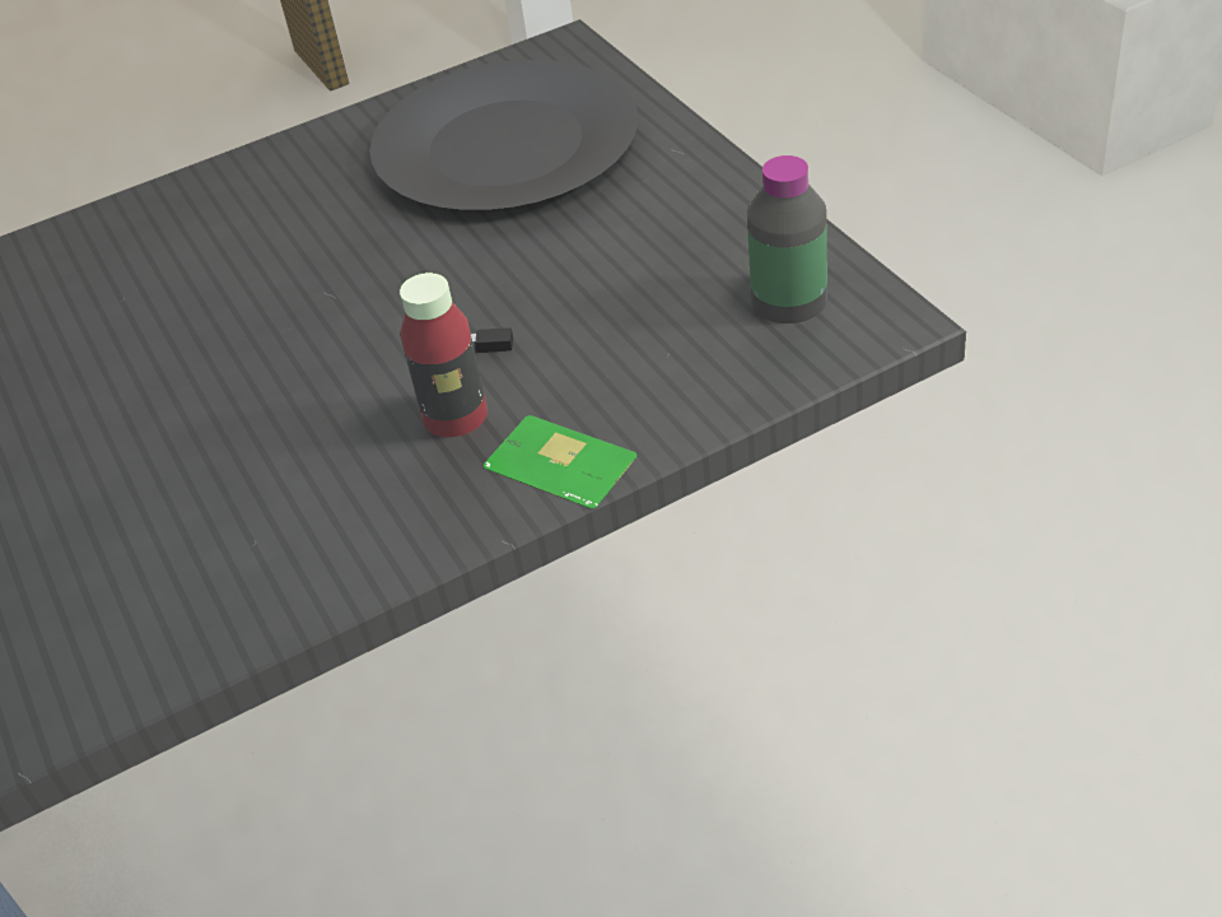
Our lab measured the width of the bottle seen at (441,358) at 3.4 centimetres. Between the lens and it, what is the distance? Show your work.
Actual size = 3.4 cm (from the question)
Edge pixels: (408, 363), (472, 347)
Size in the image = √((472 − 408)² + (363 − 347)²) = 66 px
Focal length ≈ 1500 px
Distance from the camera = focal length × actual size ÷ size in the image = 1500 × 3.4 ÷ 66 = 77.3 cm
